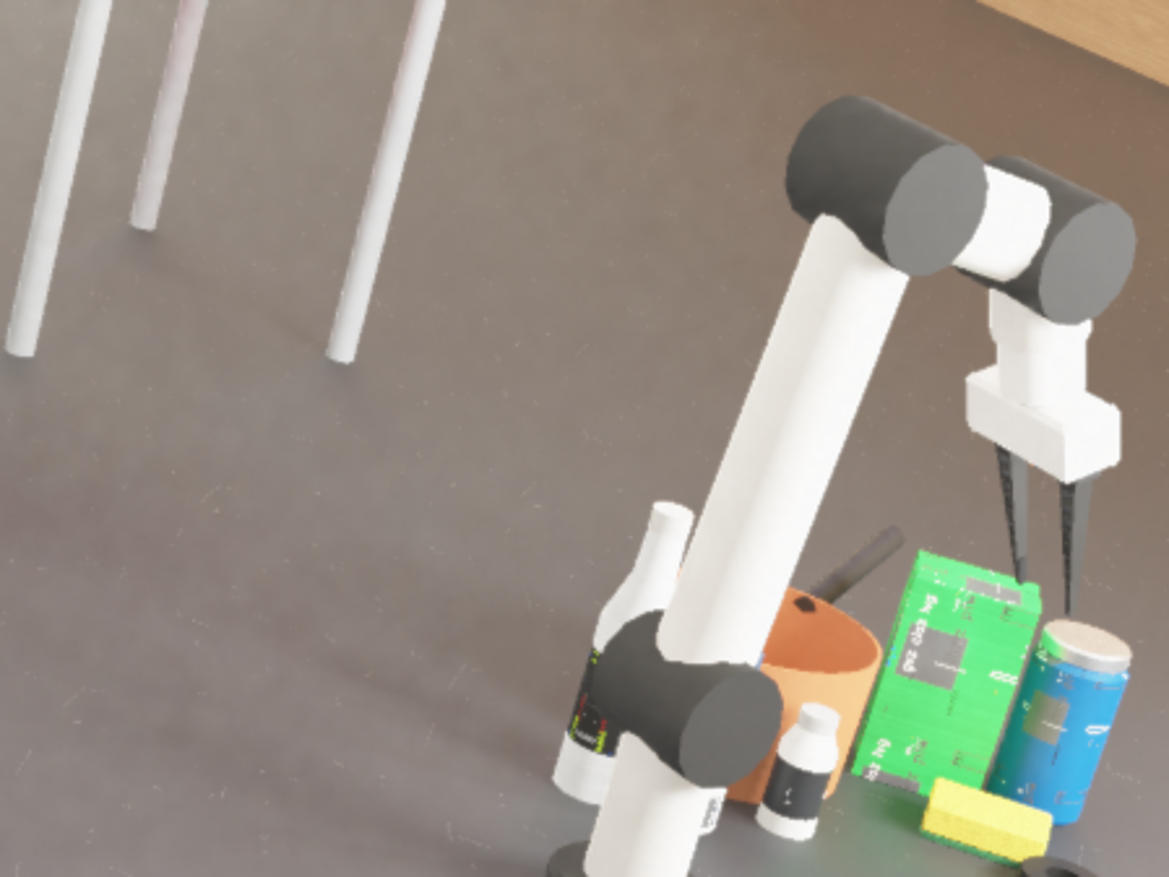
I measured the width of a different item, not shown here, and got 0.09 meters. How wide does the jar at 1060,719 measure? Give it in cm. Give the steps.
Distance from the camera ≈ 279.2 cm
Opposite edges: (1013, 706), (1106, 739)
Size in the image = sqrt((1106 - 1013)^2 + (739 - 706)^2) = 99 px
Focal length ≈ 3480 px
Physical size = distance from the camera * size in the image / focal length = 279.2 * 99 / 3480 = 7.9 cm
